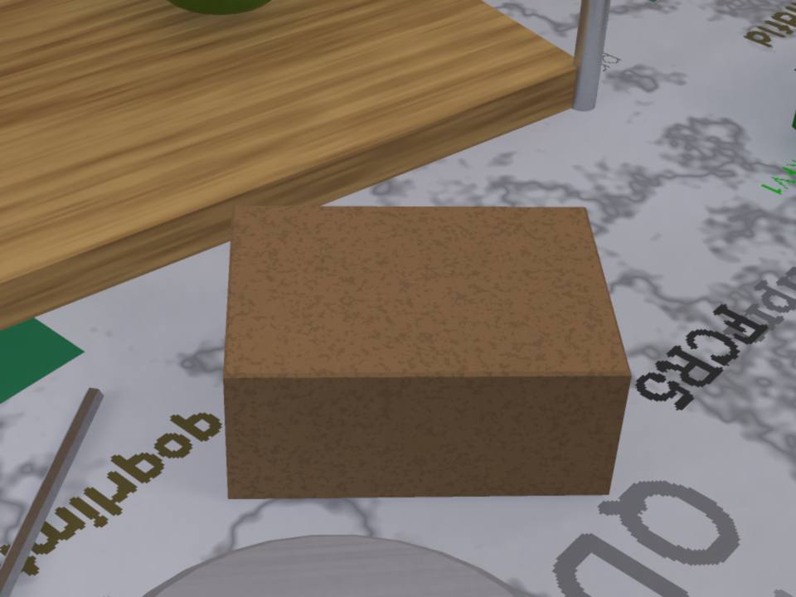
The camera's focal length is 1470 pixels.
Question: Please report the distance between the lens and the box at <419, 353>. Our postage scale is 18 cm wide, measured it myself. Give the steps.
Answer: Physical size ≈ 9.5 cm
Endpoints: (225, 352), (624, 352)
Apparent size = 624 − 225 = 399 px
Depth = focal length × physical size / apparent size = 1470 × 9.5 / 399 = 35.0 cm
